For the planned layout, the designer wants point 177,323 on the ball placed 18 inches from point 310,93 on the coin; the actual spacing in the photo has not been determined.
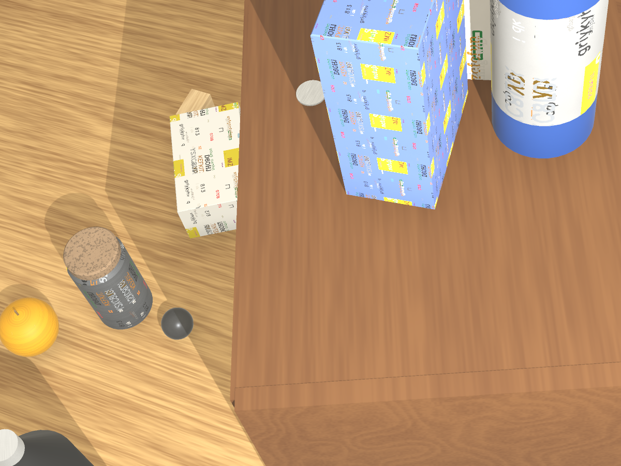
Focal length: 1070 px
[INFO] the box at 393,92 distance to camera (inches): 26.5
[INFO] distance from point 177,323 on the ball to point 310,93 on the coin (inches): 20.7
